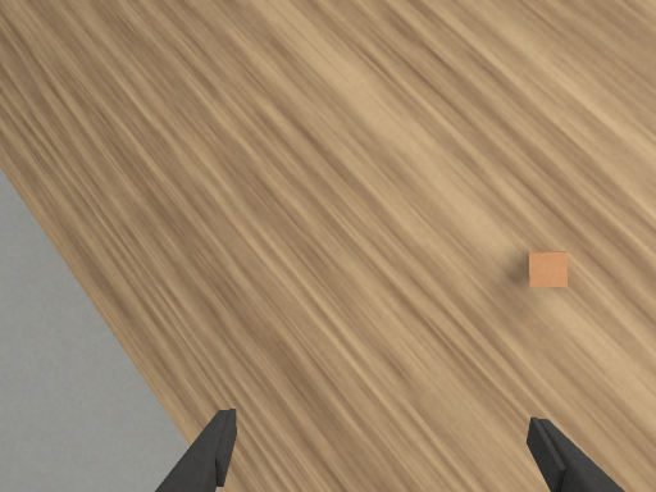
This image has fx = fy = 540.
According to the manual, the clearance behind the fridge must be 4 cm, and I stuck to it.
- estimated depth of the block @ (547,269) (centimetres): 30
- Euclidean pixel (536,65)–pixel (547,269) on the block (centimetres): 12
